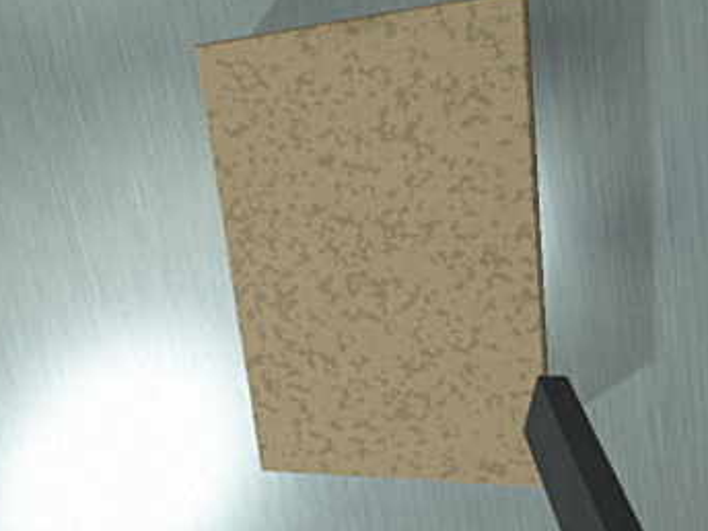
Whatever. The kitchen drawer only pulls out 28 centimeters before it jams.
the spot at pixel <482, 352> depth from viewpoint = 18 centimeters
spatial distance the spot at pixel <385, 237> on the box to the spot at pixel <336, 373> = 4 centimeters
